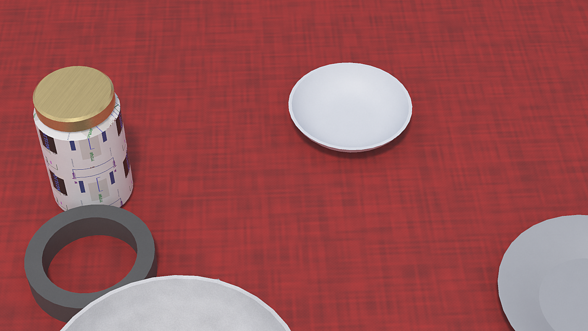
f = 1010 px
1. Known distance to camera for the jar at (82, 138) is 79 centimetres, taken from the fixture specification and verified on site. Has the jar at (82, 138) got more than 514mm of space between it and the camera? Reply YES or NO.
YES
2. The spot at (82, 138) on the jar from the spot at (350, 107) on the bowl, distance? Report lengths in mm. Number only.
274
